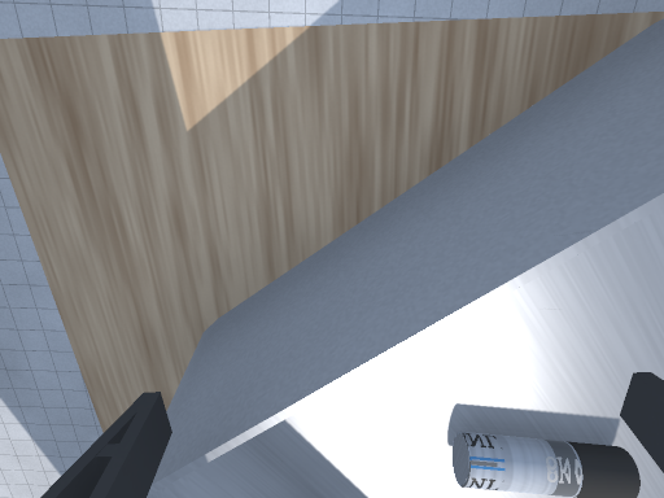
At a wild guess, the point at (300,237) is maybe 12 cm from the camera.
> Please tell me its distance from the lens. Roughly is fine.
15 cm.
